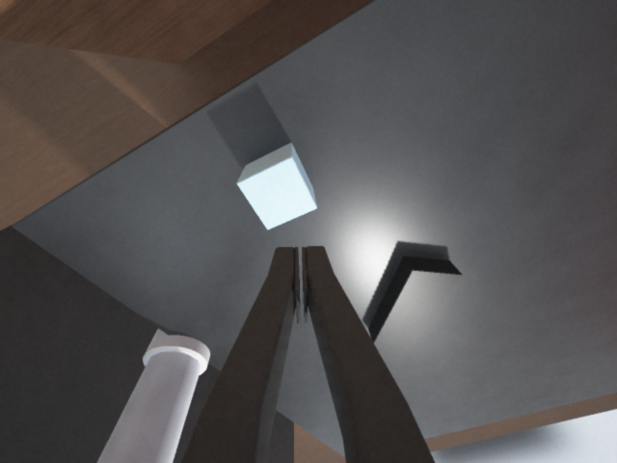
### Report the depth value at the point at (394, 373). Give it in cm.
Around 45.1 cm.

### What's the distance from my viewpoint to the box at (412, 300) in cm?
Around 29.8 cm.

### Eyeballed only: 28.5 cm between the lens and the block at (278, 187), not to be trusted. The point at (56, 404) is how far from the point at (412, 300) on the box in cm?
Around 52.1 cm.

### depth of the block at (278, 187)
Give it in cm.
Around 18.5 cm.

